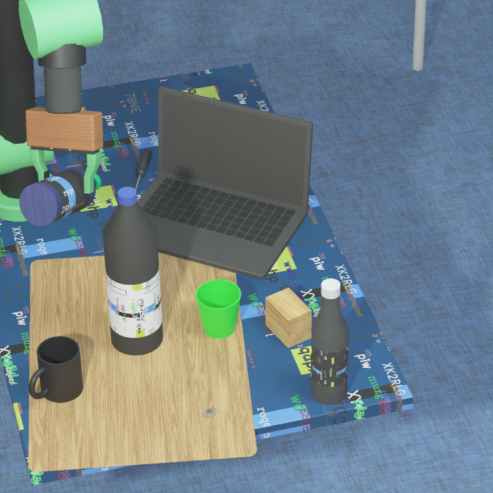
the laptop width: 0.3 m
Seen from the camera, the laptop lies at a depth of 3.5 m.
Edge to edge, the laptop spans 0.3 m.
